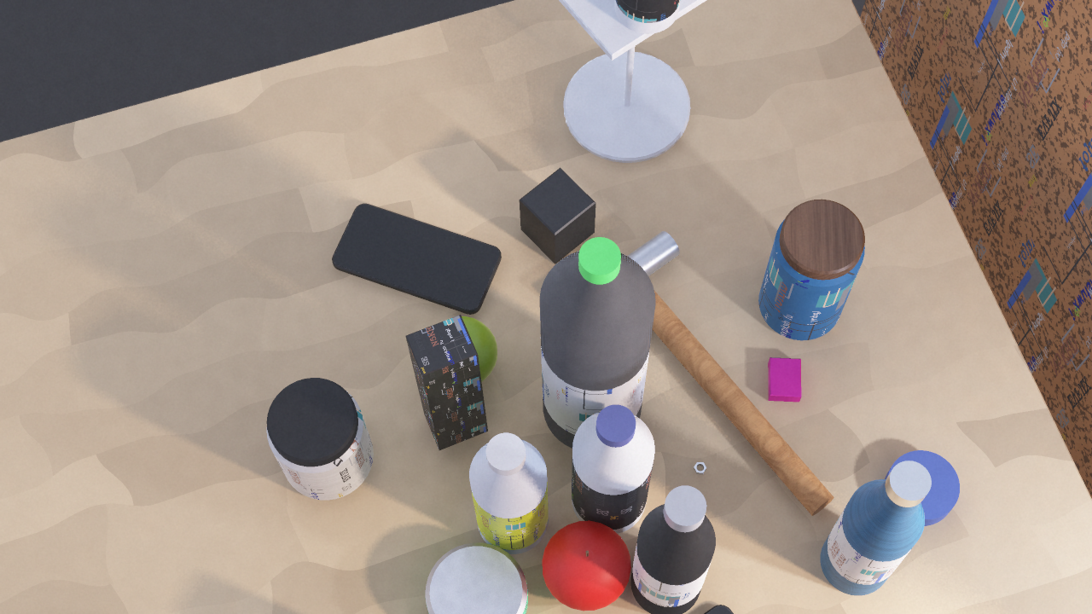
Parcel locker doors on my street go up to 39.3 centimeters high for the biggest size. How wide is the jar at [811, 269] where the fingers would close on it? I'd estimate 7.2 centimeters.
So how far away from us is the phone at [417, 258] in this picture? It's roughly 144.6 centimeters from the lens.
